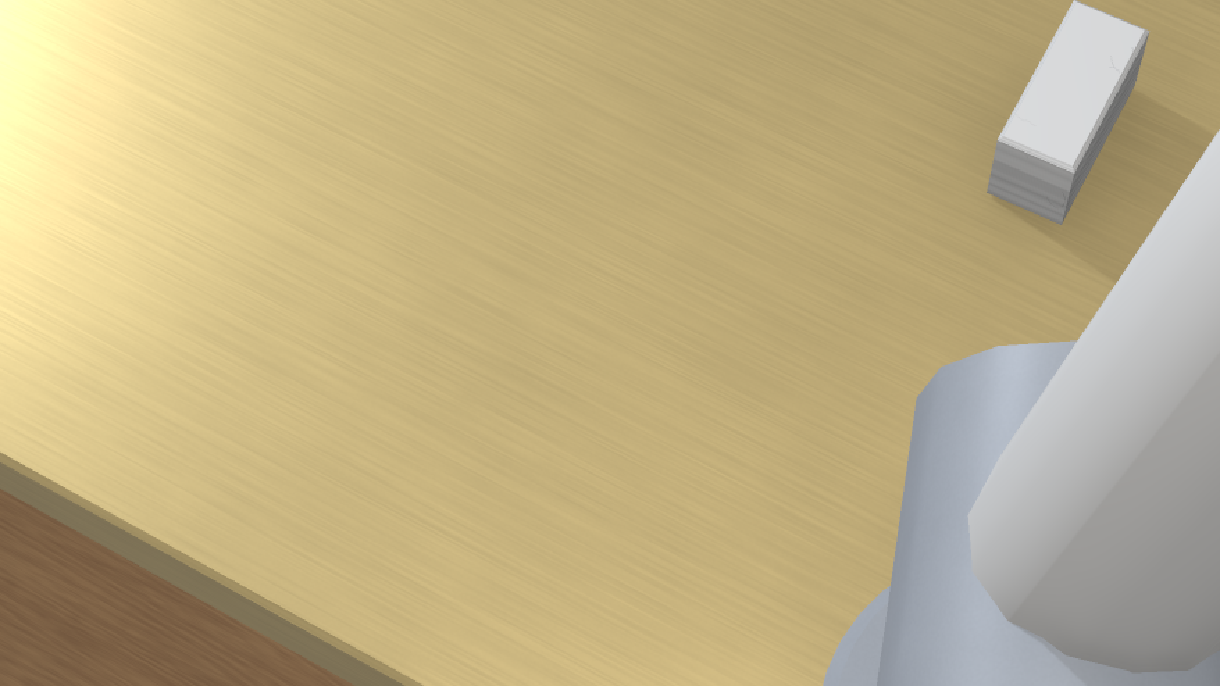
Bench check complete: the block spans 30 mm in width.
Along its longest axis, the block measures 69 mm.
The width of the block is 30 mm.
